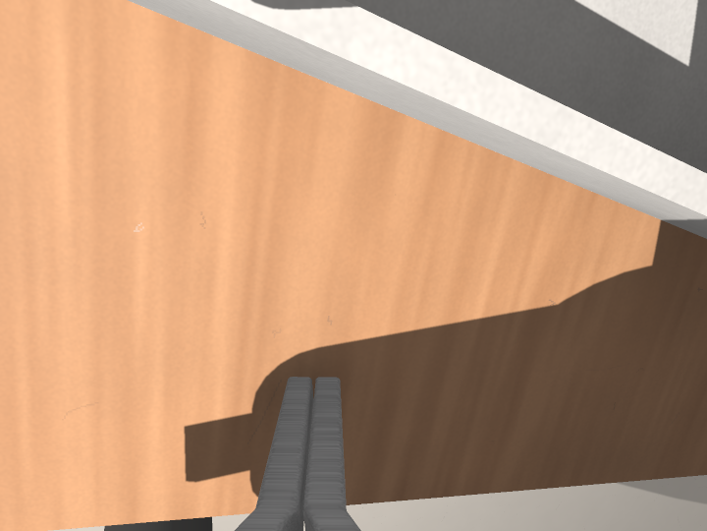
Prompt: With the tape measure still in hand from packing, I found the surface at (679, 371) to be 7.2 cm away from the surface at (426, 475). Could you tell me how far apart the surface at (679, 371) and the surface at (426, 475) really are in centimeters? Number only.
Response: 7.2

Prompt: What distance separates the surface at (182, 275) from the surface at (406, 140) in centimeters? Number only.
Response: 4.7

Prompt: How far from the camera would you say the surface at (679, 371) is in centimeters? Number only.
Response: 13.9

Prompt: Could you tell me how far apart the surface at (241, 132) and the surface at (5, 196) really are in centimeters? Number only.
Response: 3.8

